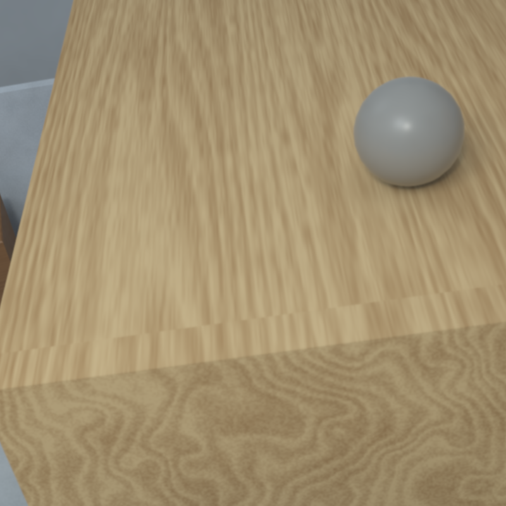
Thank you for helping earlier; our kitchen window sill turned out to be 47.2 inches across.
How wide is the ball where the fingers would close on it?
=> Approximately 1.5 inches.
